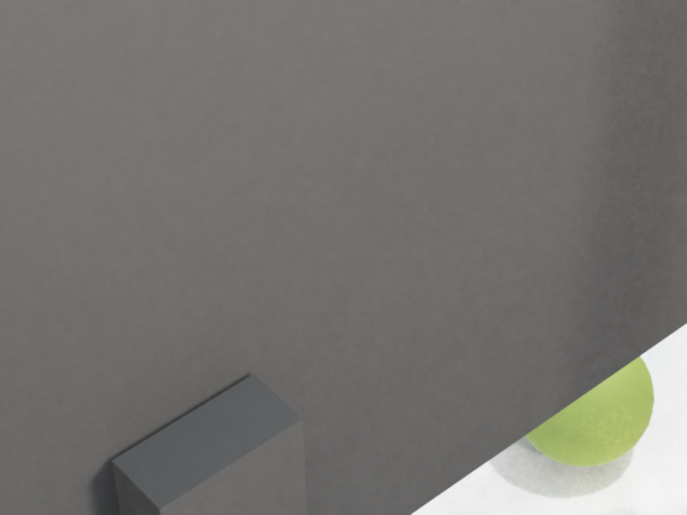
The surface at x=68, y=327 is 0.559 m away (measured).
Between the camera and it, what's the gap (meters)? 0.559 m.
